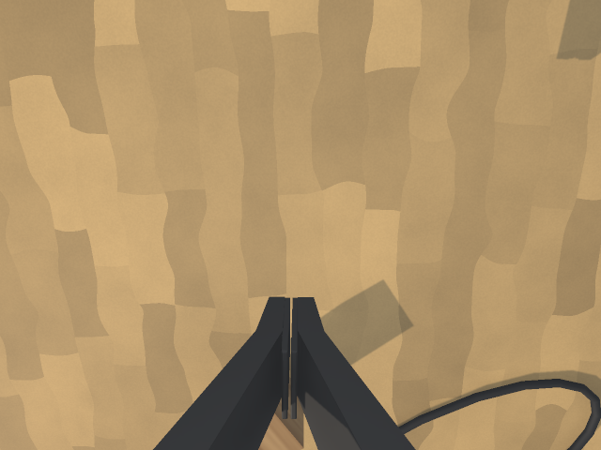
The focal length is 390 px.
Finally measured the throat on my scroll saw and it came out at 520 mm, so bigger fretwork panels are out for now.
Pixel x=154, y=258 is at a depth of 175 mm.
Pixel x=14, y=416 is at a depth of 203 mm.
